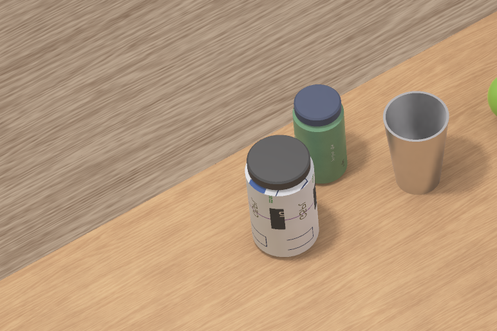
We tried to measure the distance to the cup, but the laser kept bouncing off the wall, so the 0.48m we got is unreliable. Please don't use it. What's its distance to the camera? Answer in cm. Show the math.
Actual size: about 12.4 cm
Opposite edges: (405, 191), (419, 91)
Size in the image = sqrt((419 - 405)^2 + (191 - 91)^2) = 101 px
Focal length: about 2560 px
Distance from the camera = focal length * actual size / size in the image = 2560 * 12.4 / 101 = 314.3 cm
